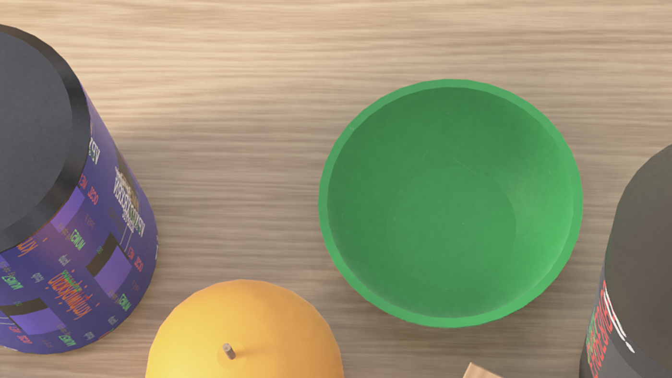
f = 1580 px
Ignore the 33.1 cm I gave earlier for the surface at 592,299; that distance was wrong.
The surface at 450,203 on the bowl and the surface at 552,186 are 3.6 cm apart.
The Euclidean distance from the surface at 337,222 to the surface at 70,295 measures 9.2 cm.
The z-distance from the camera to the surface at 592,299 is 52.6 cm.
